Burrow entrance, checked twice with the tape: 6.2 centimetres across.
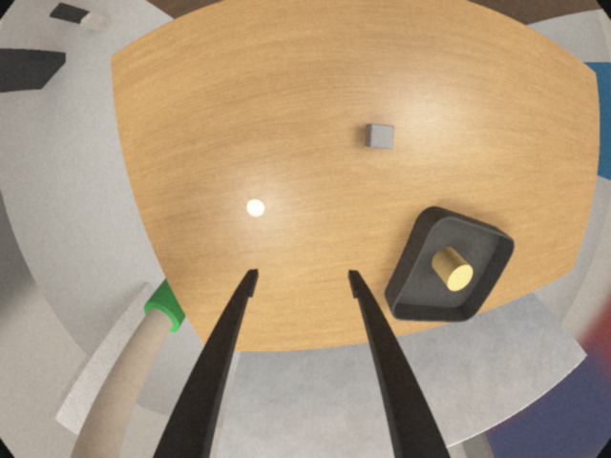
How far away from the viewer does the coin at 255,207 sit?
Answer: 31 centimetres
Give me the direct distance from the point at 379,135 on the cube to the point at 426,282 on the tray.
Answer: 26.8 centimetres
